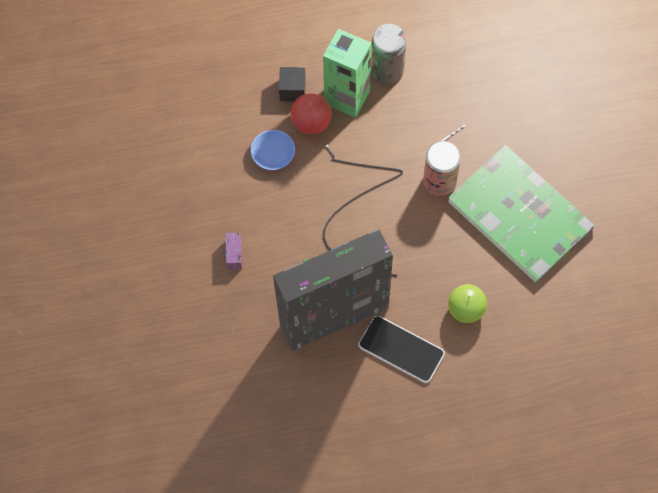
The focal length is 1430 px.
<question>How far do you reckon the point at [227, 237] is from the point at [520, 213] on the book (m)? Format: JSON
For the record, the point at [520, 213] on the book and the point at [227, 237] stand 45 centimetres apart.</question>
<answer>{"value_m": 0.45}</answer>
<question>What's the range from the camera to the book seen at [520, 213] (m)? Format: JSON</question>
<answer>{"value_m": 2.2}</answer>
